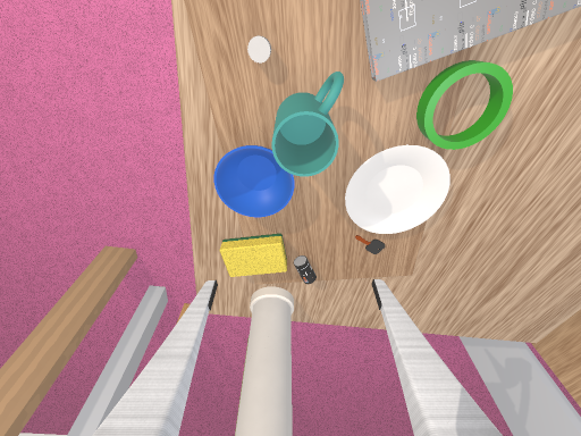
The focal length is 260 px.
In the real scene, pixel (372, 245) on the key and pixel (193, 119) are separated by 34 centimeters, point to point.
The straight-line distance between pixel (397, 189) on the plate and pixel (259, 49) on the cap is 26 centimeters.
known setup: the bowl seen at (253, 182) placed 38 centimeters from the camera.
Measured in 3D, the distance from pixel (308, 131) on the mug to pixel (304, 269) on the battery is 23.2 centimeters.
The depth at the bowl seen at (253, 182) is 38 centimeters.
